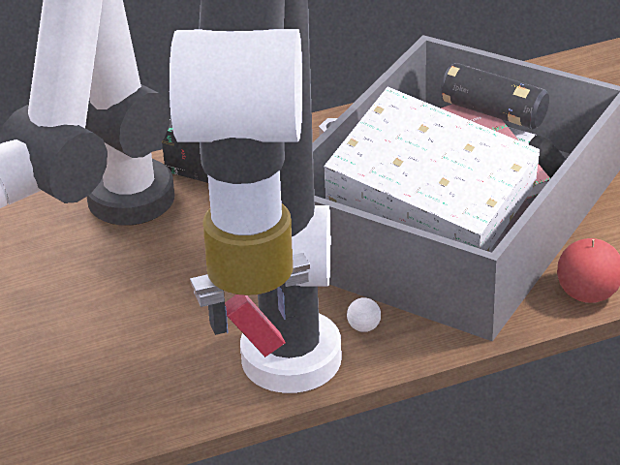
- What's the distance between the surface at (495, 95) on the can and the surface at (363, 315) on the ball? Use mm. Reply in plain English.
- Approximately 377 millimeters.
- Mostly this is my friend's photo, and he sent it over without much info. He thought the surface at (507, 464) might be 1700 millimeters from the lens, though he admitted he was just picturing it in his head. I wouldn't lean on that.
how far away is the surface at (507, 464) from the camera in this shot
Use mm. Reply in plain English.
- That's 2760 millimeters.
